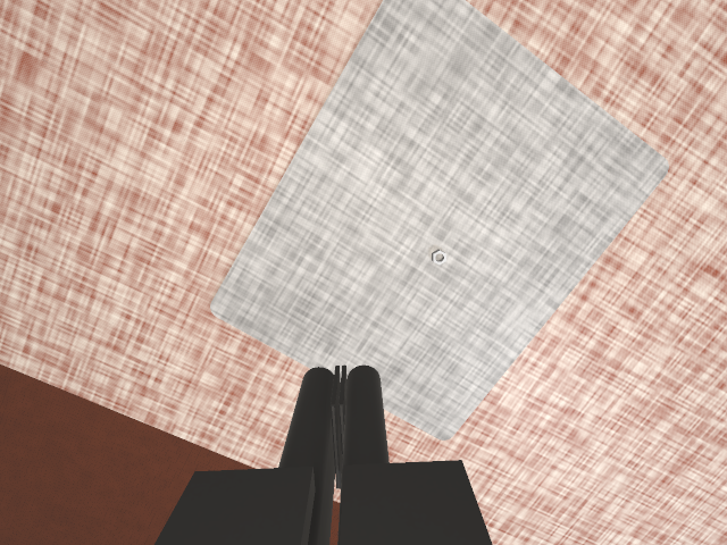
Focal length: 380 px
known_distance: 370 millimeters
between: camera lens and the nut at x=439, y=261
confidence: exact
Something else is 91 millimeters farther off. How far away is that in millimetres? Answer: 461 millimeters
